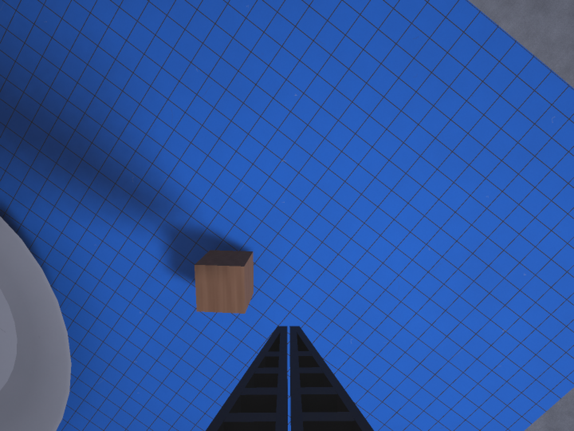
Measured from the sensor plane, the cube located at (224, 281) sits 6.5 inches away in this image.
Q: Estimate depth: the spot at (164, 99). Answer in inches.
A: 6.9 inches
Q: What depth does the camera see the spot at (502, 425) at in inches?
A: 7.7 inches
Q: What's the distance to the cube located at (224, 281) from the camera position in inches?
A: 6.5 inches
